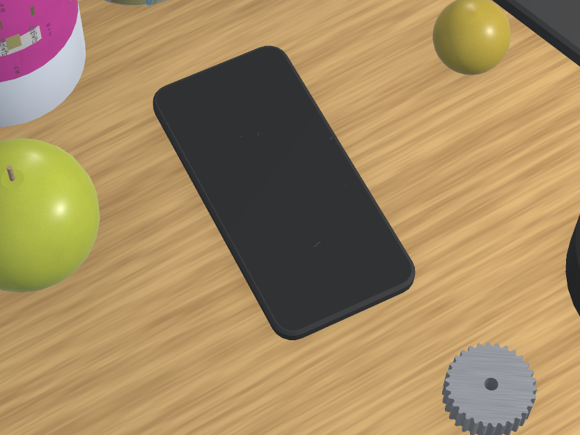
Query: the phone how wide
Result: 3 inches or so.
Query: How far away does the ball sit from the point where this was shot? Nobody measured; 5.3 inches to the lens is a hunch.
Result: It's roughly 31 inches from the lens.
